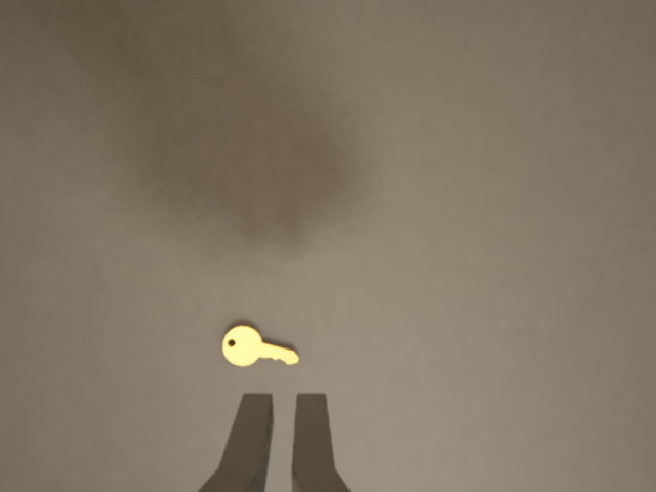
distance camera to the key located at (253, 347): 200mm
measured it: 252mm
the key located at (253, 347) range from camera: 252mm
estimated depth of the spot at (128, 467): 252mm
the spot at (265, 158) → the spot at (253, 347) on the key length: 116mm
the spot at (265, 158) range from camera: 263mm
